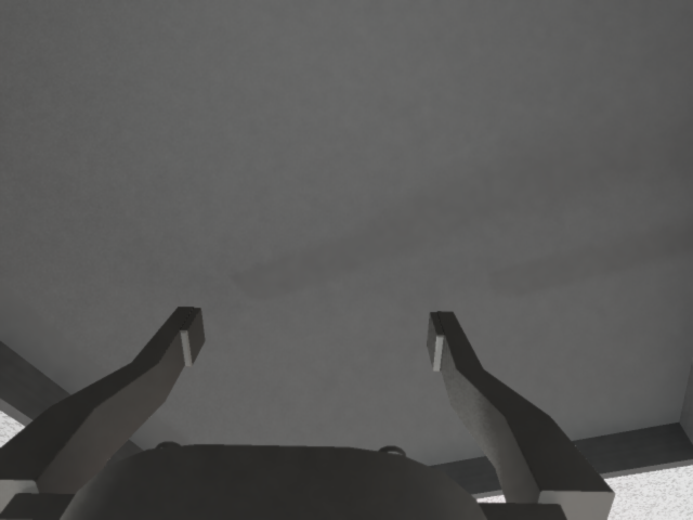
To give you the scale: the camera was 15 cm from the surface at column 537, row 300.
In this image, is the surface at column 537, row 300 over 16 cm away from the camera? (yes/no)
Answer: no
